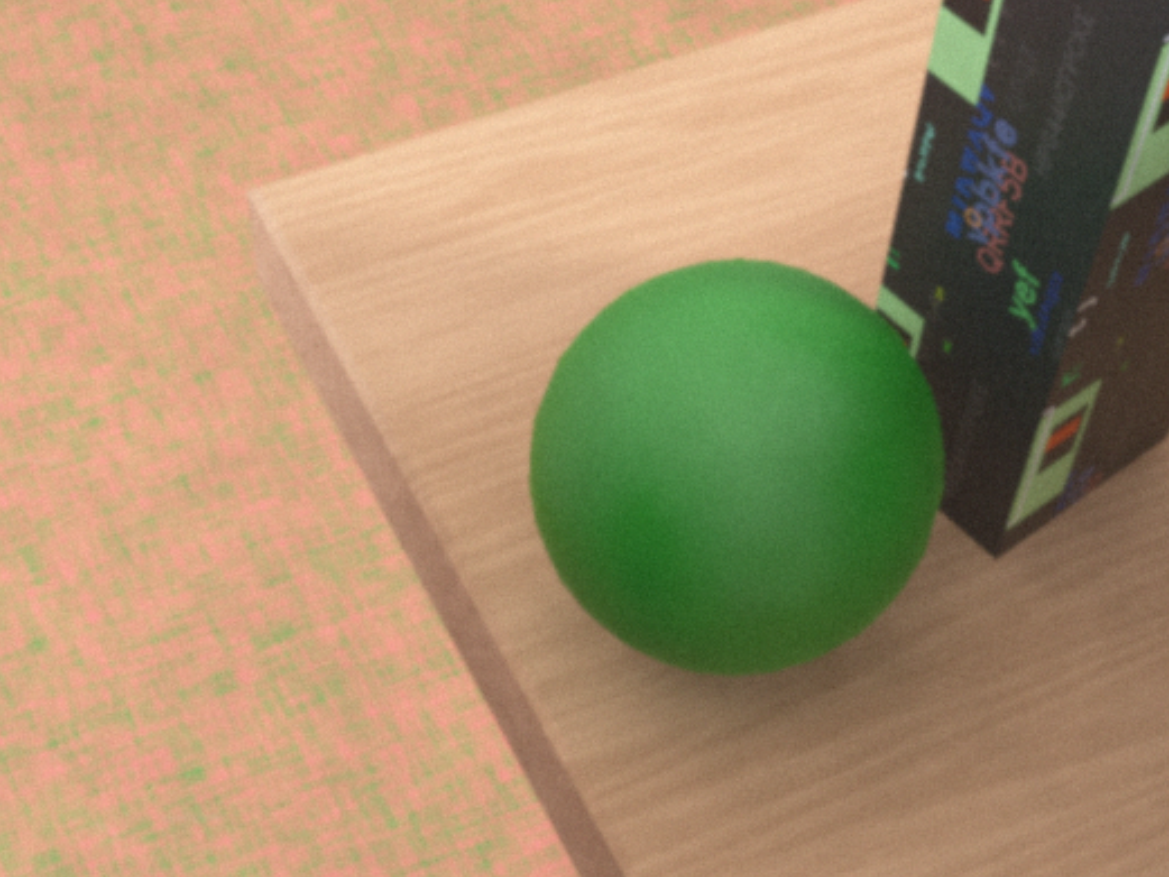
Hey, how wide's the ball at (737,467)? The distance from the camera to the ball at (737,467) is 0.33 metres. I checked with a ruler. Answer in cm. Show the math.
Distance from the camera ≈ 33.0 cm (from the question)
Edges: (590, 614), (883, 321)
Size in pixels = √((883 − 590)² + (614 − 321)²) = 414 px
Focal length ≈ 2230 px
Physical size = distance from the camera × size in pixels ÷ focal length = 33.0 × 414 ÷ 2230 = 6.1 cm
